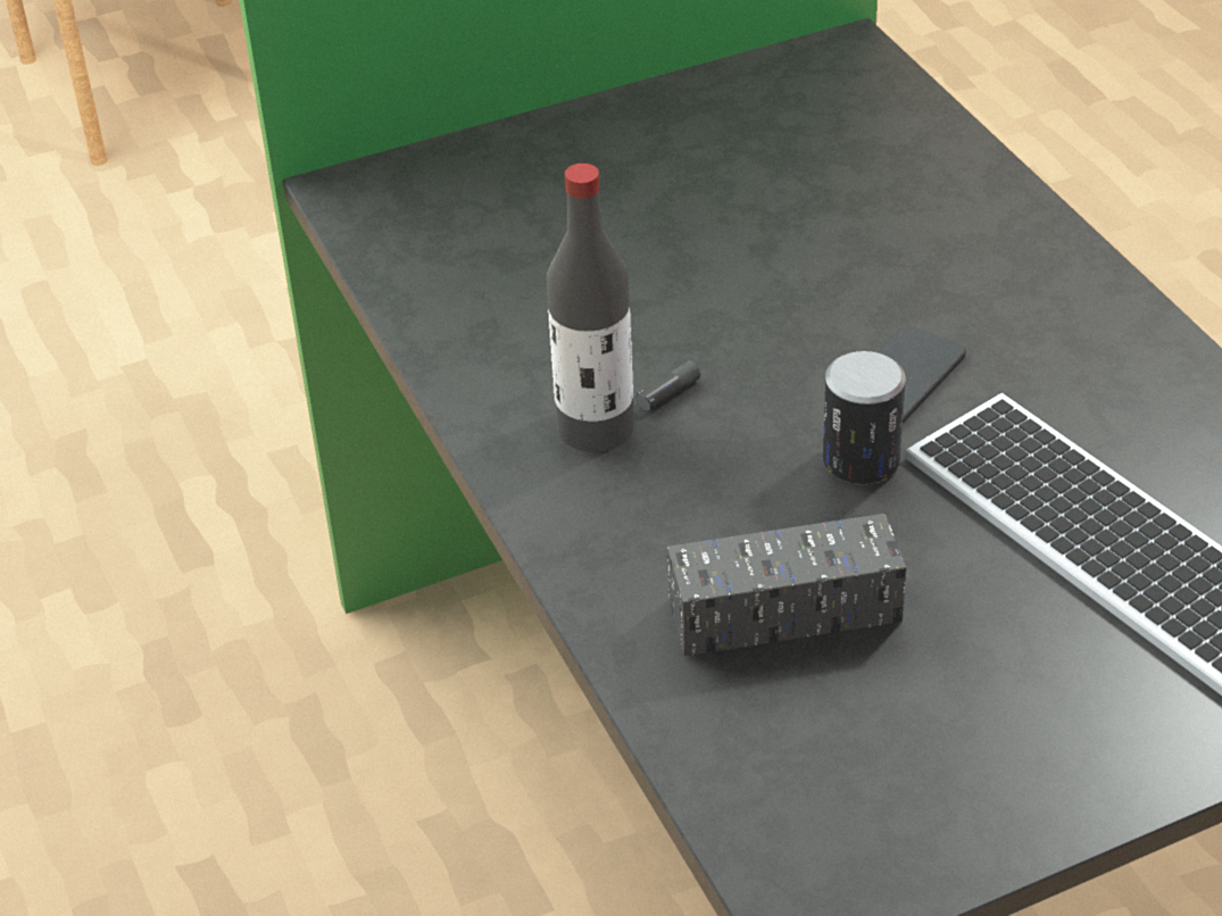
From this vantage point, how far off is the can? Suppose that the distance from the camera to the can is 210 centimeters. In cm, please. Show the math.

Distance = 210.0 cm (from the question)
No estimate is needed, so the answer is 210.0 cm.
